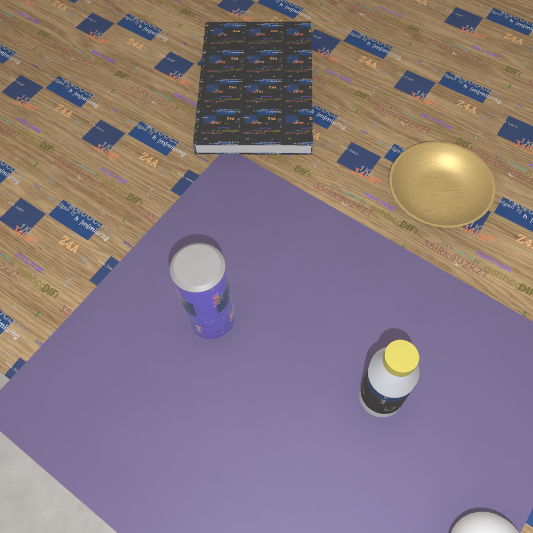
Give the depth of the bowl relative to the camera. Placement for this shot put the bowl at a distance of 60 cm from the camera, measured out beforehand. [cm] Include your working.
Distance ≈ 60.0 cm (as stated)
Answer: 60.0 cm
